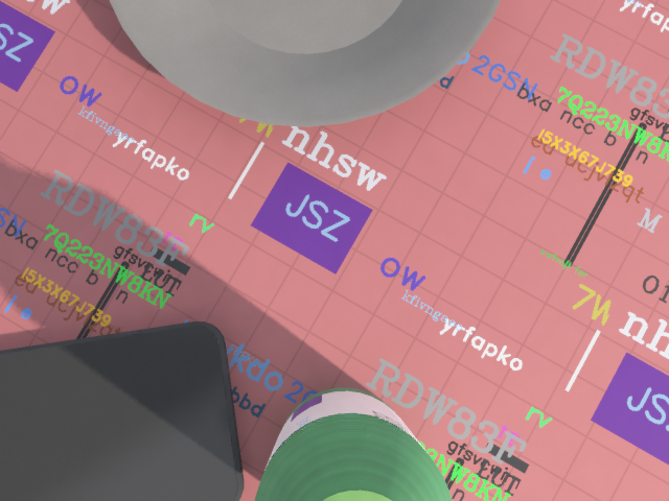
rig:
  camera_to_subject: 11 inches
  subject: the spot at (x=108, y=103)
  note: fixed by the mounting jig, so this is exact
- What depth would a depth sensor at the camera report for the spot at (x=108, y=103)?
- 11 inches, going by the figure you gave.
